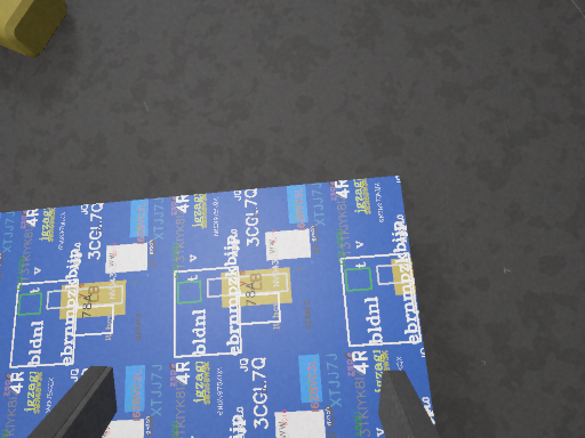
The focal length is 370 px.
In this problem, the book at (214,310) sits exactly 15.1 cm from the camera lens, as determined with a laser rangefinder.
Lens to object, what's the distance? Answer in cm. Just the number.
15.1
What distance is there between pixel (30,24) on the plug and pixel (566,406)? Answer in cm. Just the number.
32.6
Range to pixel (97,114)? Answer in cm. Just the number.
20.9
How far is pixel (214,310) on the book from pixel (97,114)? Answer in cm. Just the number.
13.7
